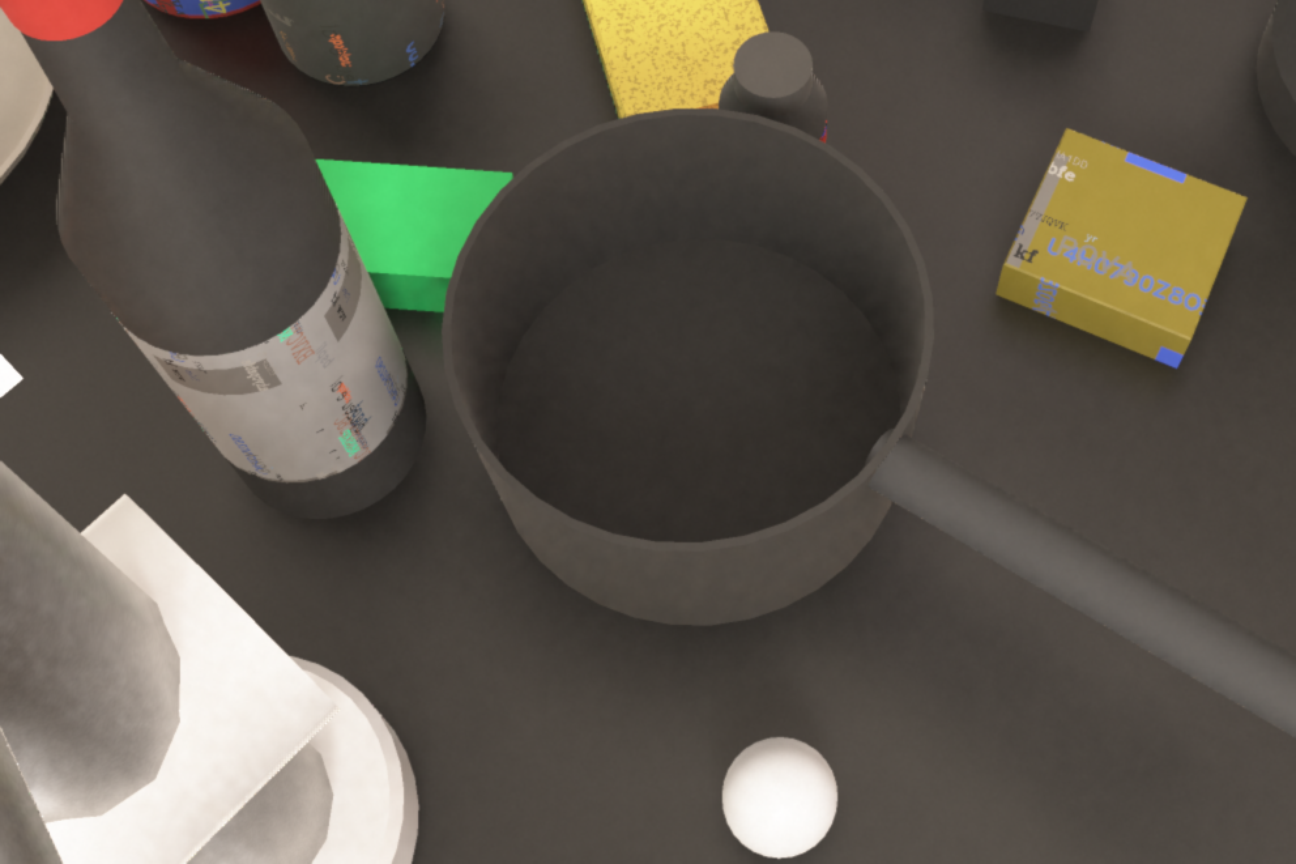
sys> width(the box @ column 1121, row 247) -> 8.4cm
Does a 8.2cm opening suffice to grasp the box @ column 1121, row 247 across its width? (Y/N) N
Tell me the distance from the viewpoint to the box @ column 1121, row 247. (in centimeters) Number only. 74.1
